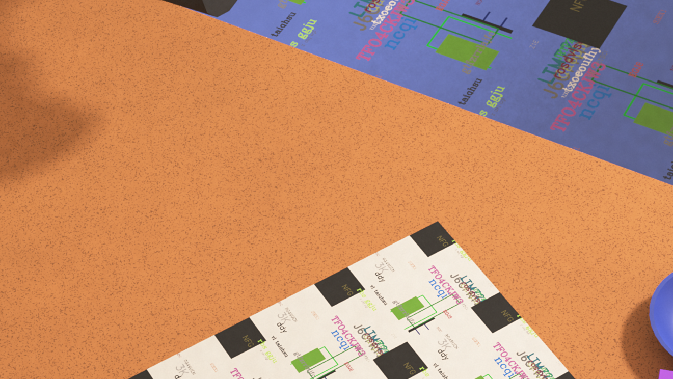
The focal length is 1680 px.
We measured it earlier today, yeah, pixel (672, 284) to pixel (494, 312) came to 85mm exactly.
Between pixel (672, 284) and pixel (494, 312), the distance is 85mm.
